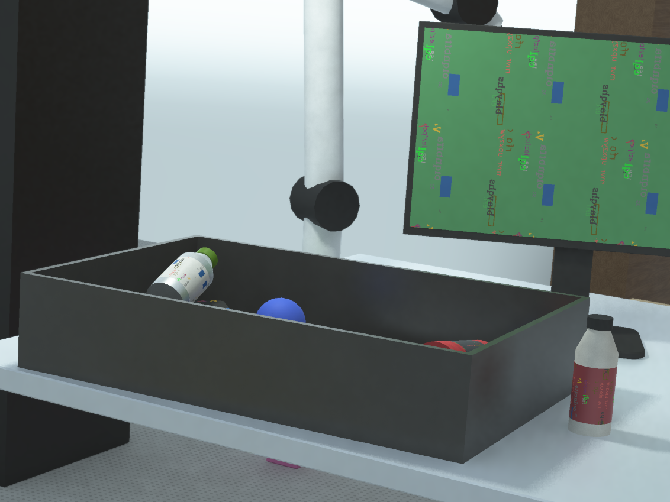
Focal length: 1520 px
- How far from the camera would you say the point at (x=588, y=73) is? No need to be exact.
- Approx. 2.2 metres.
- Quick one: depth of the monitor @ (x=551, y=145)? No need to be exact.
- Approx. 2.2 metres.
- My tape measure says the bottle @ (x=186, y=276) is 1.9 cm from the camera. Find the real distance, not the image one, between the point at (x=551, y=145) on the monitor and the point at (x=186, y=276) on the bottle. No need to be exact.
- Approx. 0.6 metres.
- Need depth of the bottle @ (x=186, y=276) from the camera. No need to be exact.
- About 1.9 metres, going by the photo. Is 1.9 cm a typo?
